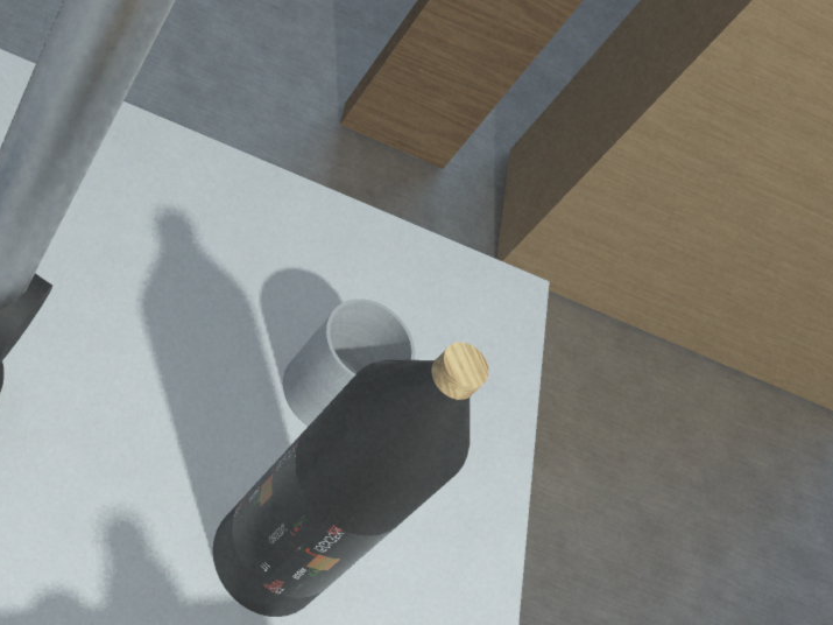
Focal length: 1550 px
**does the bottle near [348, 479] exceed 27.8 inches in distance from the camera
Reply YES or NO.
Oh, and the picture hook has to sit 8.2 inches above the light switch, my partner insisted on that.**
YES

